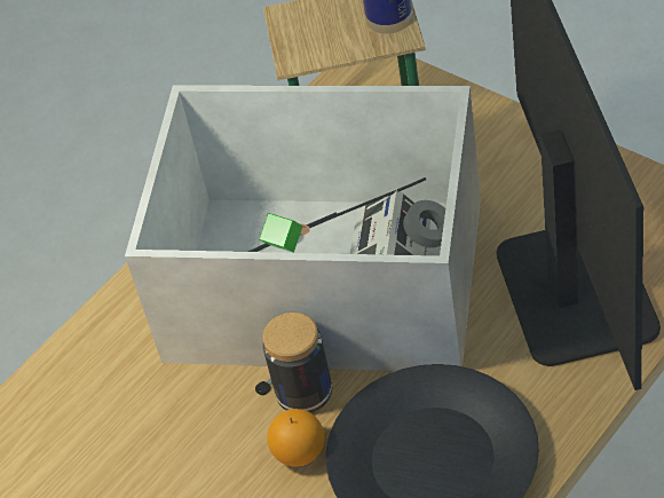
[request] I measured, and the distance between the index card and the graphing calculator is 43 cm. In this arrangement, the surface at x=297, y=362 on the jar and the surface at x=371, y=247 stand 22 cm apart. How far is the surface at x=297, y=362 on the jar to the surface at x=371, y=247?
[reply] 22 cm.
